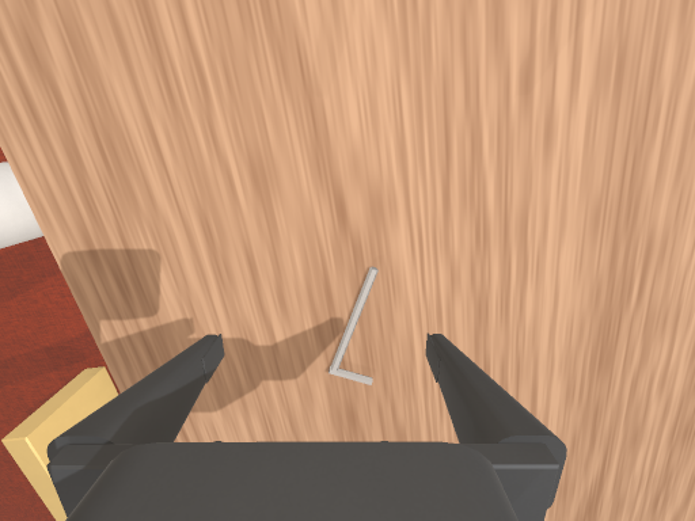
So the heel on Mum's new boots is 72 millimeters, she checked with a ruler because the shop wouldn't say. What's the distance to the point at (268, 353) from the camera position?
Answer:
203 millimeters or so.
